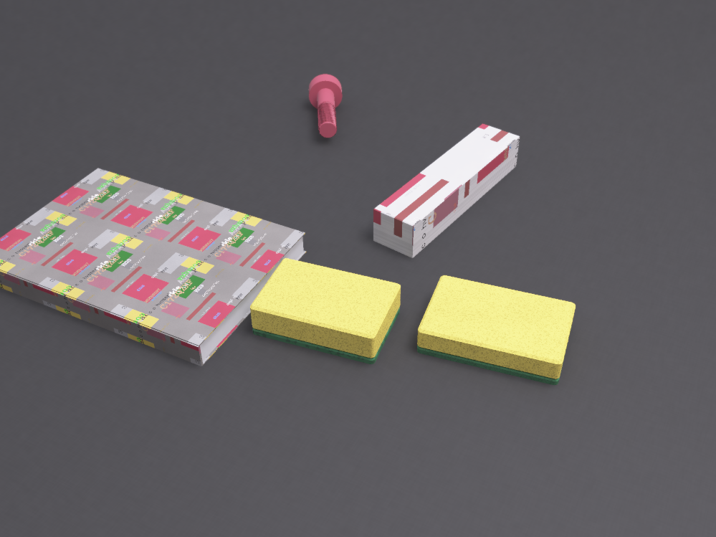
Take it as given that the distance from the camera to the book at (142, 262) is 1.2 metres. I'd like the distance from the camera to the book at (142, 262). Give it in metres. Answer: 1.2 metres.
